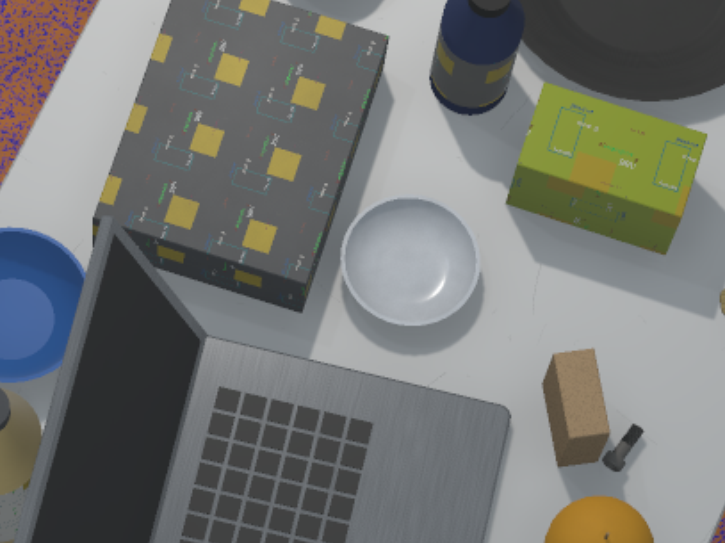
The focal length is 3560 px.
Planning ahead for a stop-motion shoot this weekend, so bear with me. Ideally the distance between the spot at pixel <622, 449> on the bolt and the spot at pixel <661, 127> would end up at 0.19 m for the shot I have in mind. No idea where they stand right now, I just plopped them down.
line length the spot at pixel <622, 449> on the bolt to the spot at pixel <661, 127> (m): 0.23
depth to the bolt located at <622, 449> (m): 2.5
